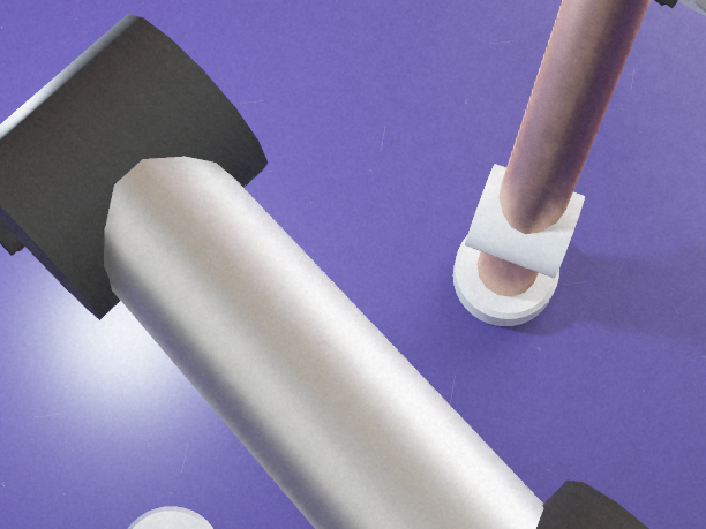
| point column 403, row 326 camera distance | 134.6 cm |
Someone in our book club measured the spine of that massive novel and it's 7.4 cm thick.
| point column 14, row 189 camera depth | 76.6 cm |
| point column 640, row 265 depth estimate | 136 cm |
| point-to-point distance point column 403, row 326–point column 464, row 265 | 7.6 cm |
